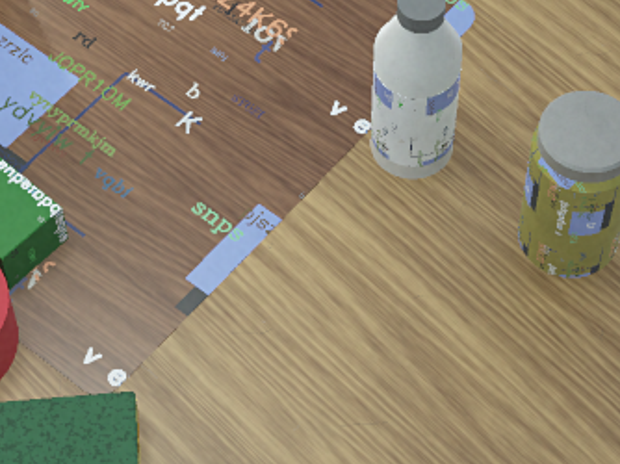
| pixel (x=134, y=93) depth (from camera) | 1355 mm |
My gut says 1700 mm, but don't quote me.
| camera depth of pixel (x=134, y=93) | 1355 mm |
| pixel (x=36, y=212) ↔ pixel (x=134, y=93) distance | 139 mm |
